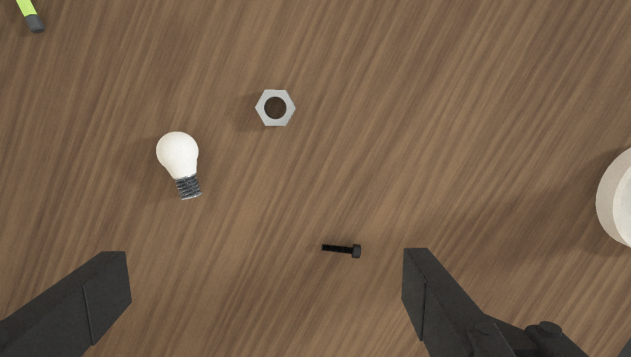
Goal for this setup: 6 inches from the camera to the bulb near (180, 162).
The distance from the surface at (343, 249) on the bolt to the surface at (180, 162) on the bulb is 5.5 inches.
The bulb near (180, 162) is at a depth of 10.2 inches.
